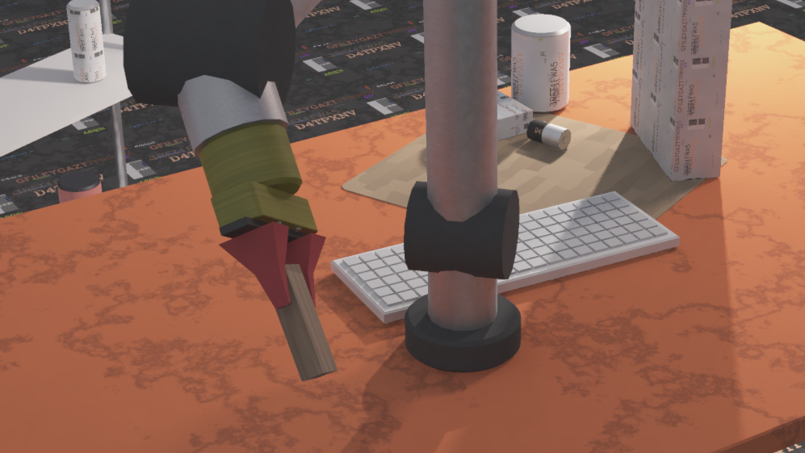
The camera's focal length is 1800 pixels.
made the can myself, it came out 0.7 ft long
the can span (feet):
0.7
